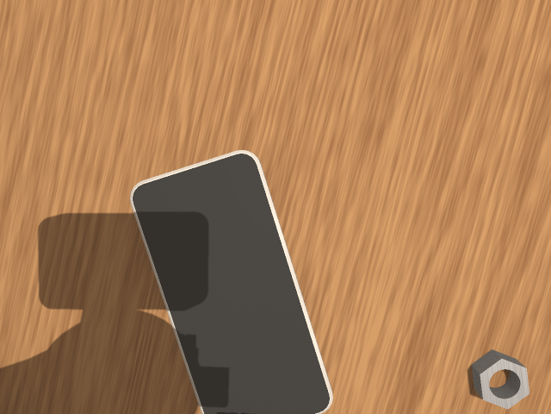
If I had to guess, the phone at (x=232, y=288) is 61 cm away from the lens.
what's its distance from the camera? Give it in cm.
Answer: ~27.9 centimetres.
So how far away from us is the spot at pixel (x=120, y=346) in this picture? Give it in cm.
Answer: ~29.3 centimetres.
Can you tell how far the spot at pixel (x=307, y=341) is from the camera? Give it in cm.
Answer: ~28 centimetres.
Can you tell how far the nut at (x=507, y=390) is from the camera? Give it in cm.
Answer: ~28 centimetres.
